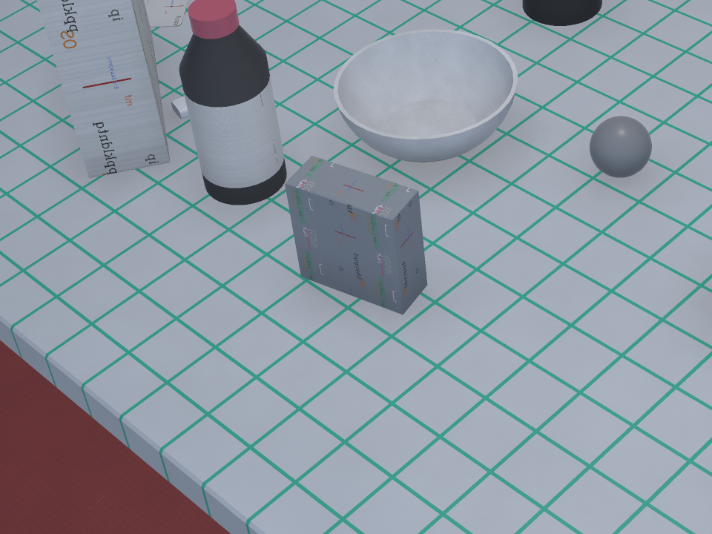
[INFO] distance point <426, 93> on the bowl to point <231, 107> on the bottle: 6.7 in
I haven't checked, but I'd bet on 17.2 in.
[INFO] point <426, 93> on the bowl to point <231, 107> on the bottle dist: 6.7 in
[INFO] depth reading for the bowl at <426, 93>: 40.7 in
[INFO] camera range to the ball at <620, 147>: 36.6 in
